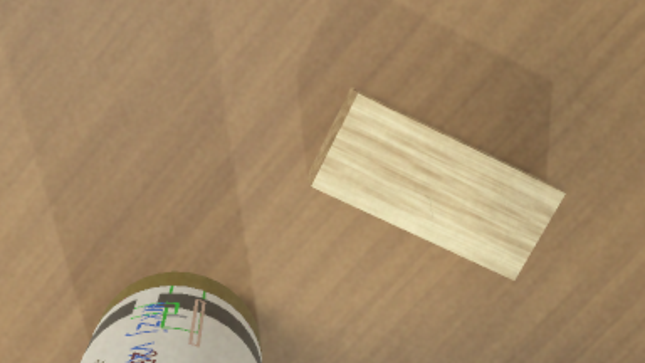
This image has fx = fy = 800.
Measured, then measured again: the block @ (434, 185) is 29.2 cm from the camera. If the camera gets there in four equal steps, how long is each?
7.3 cm
